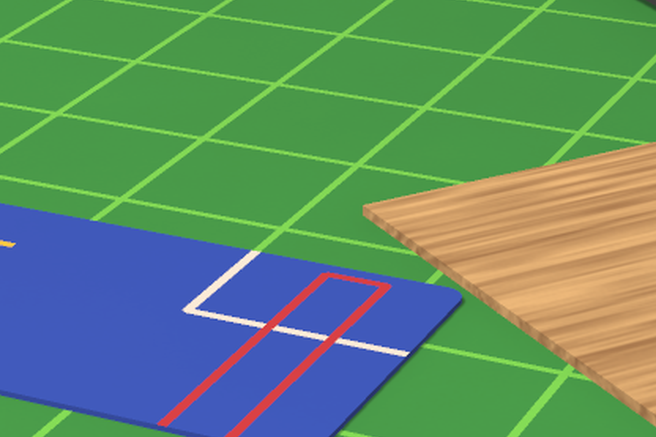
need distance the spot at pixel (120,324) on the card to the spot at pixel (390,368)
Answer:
about 0.04 m
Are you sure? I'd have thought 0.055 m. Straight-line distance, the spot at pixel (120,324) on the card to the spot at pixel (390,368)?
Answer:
about 0.04 m
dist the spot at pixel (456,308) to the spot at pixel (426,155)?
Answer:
about 0.057 m
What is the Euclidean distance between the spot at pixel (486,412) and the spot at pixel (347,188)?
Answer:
about 0.077 m
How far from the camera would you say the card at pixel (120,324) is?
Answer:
about 0.362 m
